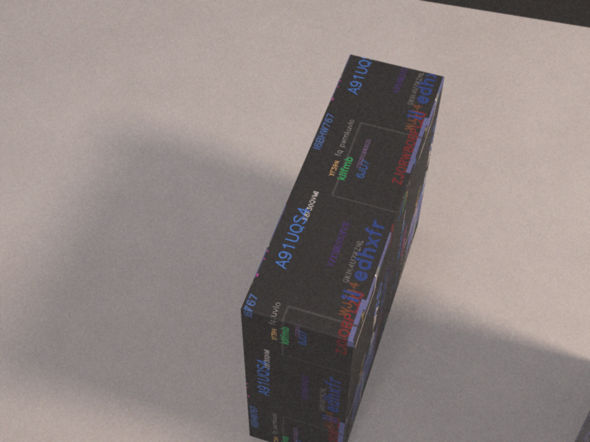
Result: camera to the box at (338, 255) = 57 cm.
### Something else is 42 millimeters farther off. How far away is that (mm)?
612 millimeters

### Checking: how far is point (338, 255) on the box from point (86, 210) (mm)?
roughly 303 millimeters

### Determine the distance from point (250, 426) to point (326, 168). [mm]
roughly 190 millimeters

